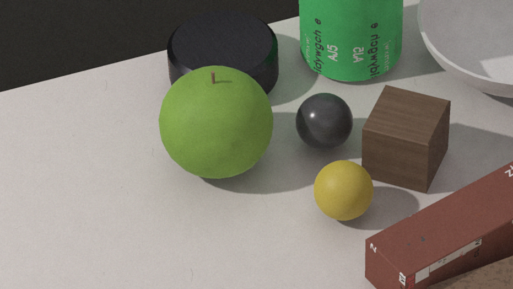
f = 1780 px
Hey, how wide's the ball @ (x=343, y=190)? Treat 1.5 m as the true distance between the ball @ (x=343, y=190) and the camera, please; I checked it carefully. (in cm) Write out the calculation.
Distance ~ 150.0 cm, as given
Endpoints: (313, 190), (373, 190)
Size in the image = 373 - 313 = 60 px
Actual size = distance * size in the image / focal length = 150.0 * 60 / 1780 = 5.1 cm
